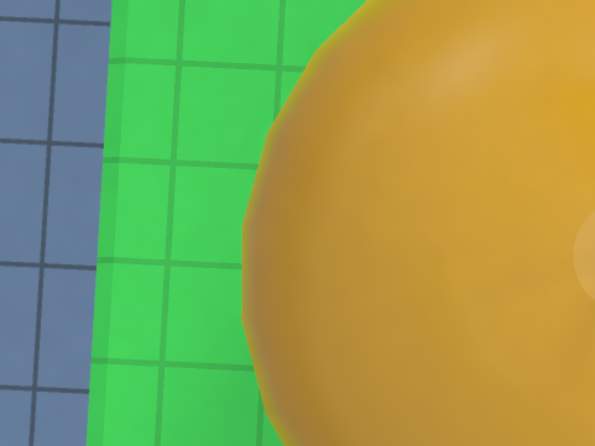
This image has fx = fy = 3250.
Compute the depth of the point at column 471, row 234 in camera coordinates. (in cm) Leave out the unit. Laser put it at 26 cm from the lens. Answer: 26
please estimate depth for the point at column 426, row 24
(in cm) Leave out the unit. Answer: 27
